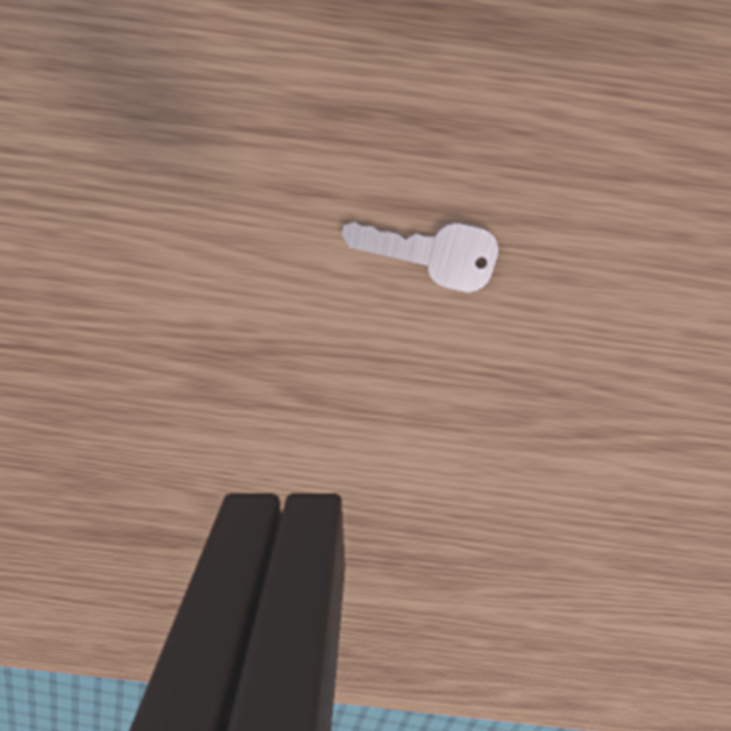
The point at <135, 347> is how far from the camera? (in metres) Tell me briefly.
Approximately 0.19 meters.

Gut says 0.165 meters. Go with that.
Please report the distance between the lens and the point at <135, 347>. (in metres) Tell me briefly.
Around 0.19 meters.

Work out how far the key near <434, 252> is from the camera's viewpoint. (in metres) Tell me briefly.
Roughly 0.165 meters.

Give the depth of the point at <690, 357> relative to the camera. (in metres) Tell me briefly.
Somewhere near 0.176 meters.

